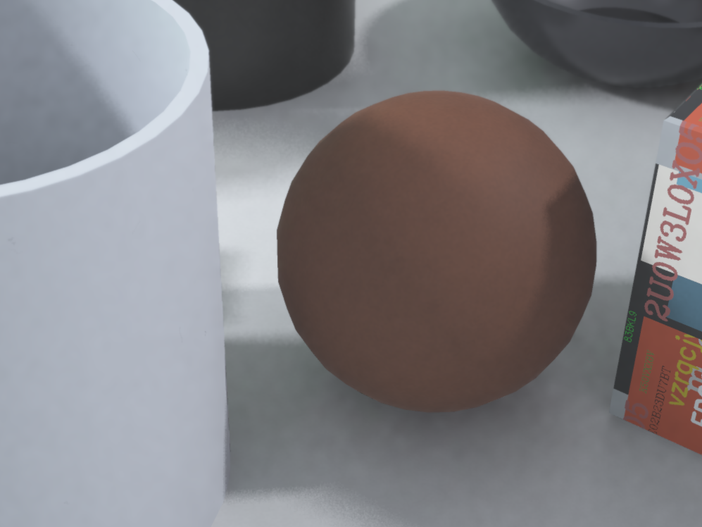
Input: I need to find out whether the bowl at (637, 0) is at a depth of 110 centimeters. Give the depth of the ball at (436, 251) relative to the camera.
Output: 24 centimeters
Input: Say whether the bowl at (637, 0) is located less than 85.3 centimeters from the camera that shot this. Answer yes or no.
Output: yes
